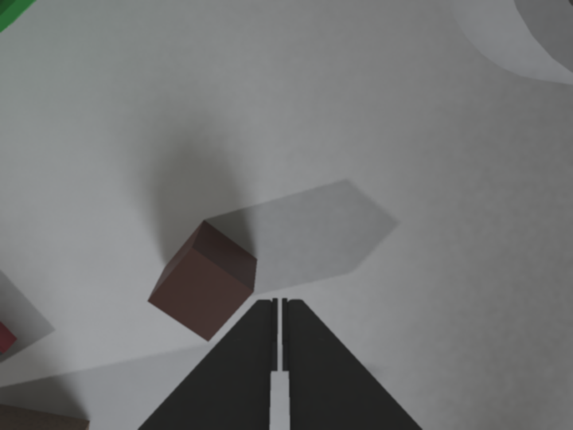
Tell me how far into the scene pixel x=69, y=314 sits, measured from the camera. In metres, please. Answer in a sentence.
Along the camera's viewing axis, pixel x=69, y=314 is 0.211 m out.
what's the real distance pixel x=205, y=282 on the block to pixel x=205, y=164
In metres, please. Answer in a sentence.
Measured point to point, pixel x=205, y=282 on the block and pixel x=205, y=164 are 0.047 m apart.
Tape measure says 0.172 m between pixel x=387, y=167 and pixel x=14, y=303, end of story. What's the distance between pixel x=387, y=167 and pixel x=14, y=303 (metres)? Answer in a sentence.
The distance from pixel x=387, y=167 to pixel x=14, y=303 is 0.172 m.
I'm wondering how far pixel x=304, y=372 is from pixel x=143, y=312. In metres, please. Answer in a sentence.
Measured point to point, pixel x=143, y=312 and pixel x=304, y=372 are 0.143 m apart.
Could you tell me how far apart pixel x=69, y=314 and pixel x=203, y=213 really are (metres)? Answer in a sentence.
The straight-line distance between pixel x=69, y=314 and pixel x=203, y=213 is 0.079 m.
